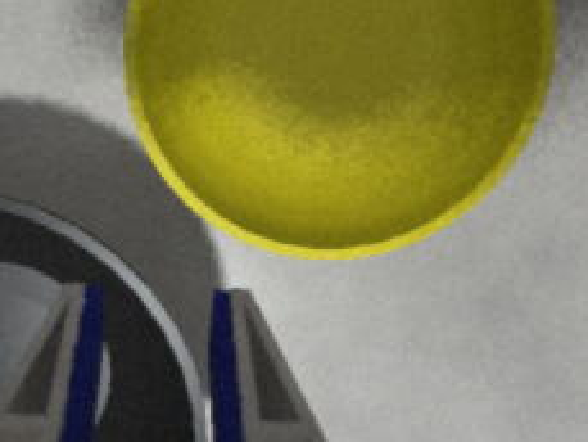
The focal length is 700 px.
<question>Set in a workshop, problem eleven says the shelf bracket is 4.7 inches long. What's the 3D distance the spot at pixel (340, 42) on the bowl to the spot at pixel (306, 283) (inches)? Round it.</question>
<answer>3 inches</answer>
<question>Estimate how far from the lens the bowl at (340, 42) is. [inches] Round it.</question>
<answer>7 inches</answer>
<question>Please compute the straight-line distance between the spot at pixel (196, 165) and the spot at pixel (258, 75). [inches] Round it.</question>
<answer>1 inch</answer>
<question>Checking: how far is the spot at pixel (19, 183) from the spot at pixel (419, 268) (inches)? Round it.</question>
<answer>5 inches</answer>
